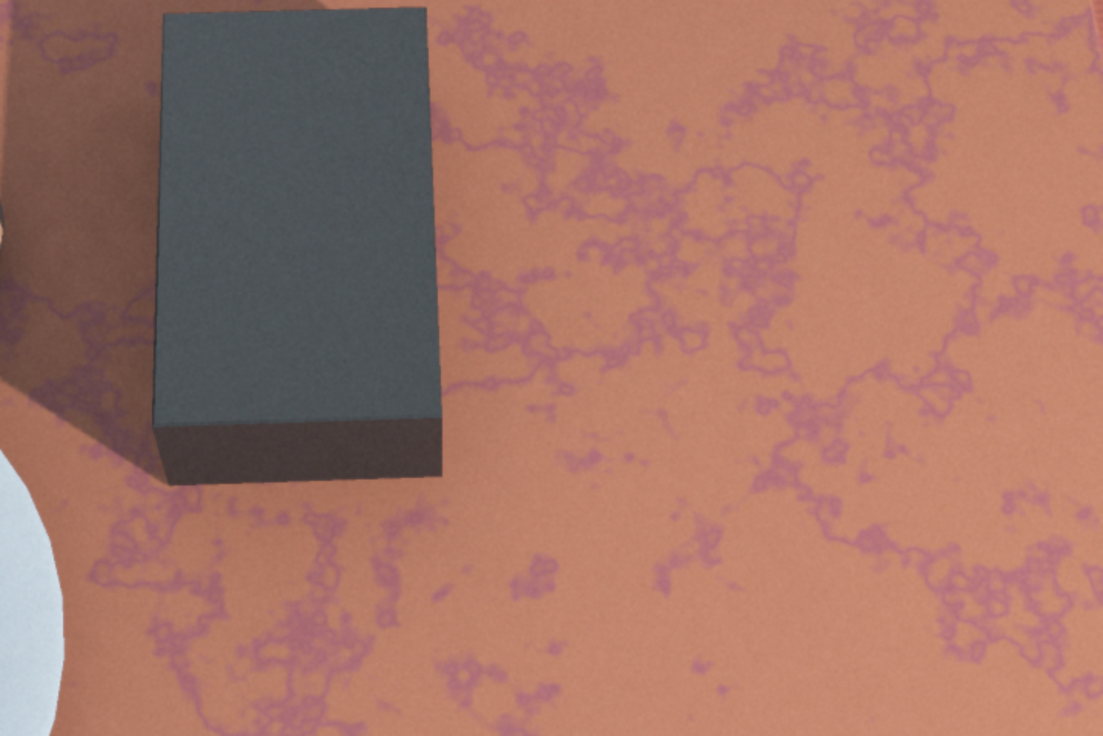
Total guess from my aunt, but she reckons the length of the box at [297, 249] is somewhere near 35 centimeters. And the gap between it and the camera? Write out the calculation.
Real size ≈ 14.6 cm
Edges: (286, 11), (298, 480)
Apparent size = √((298 − 286)² + (480 − 11)²) = 469 px
Focal length ≈ 2190 px
Distance = focal length × real size ÷ apparent size = 2190 × 14.6 ÷ 469 = 68.2 cm
